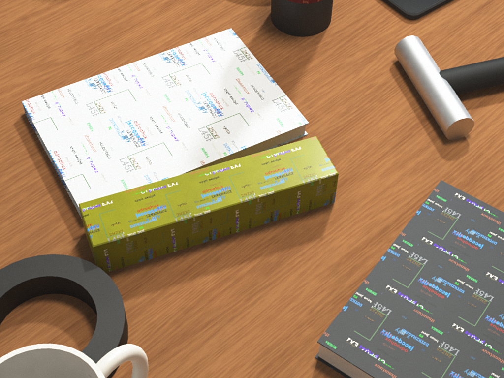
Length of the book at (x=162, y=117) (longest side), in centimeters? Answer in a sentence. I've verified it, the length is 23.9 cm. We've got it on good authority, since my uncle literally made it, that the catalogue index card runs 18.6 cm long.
You said it's 23.9 cm.
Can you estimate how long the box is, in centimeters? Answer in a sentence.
It's 22.7 cm long.
